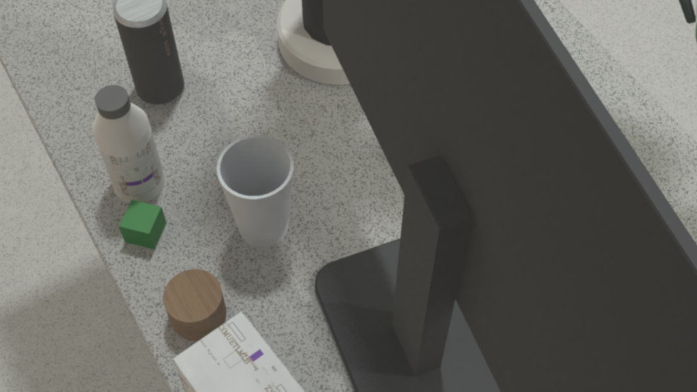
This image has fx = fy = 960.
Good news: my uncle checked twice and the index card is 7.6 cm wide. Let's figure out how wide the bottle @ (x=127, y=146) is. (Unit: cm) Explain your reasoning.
Distance from the camera ≈ 90.6 cm
Endpoints: (100, 153), (152, 134)
Span in the image = √((152 − 100)² + (153 − 134)²) = 55 px
True span = distance from the camera × span in the image / focal length = 90.6 × 55 / 960 = 5.2 cm
